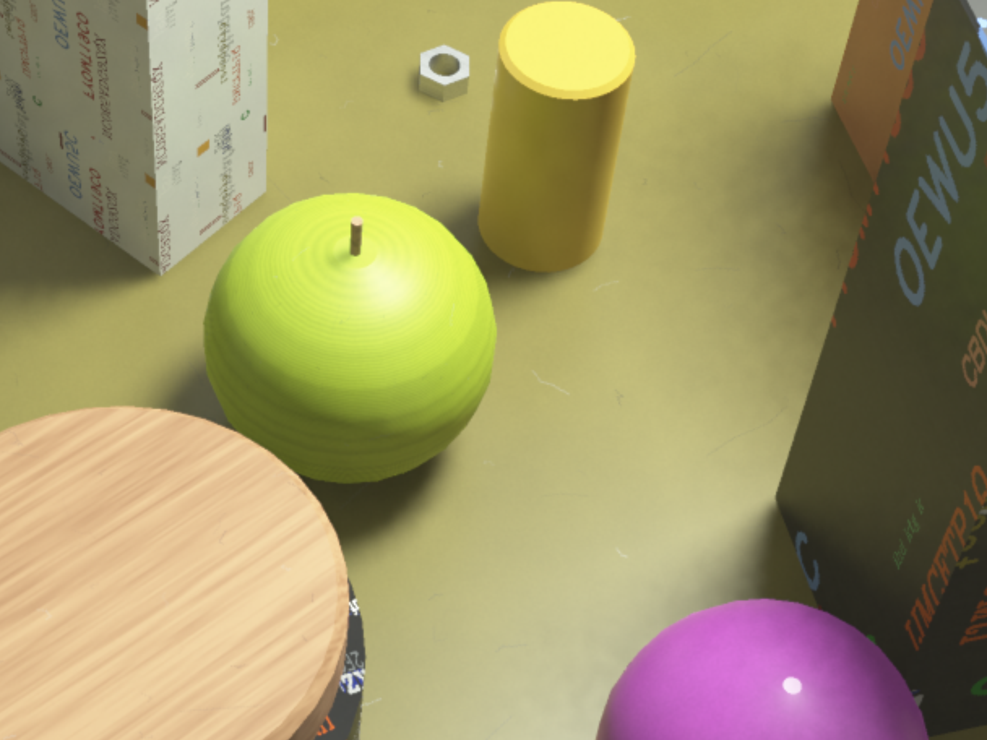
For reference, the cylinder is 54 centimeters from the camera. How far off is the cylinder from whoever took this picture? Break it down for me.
Distance from the camera ≈ 54.0 cm, as given
Answer: 54.0 cm
